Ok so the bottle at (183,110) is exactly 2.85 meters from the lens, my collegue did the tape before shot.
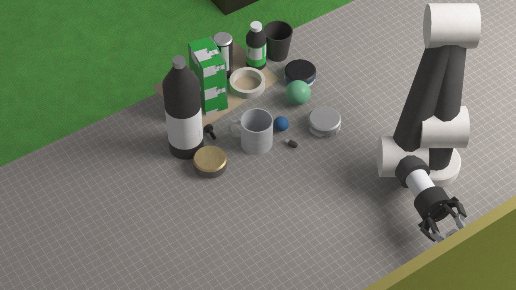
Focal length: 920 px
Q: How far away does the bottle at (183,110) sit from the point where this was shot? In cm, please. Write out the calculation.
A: Depth = 285.0 cm (your figure)
No estimate is needed, so the answer is 285.0 cm.
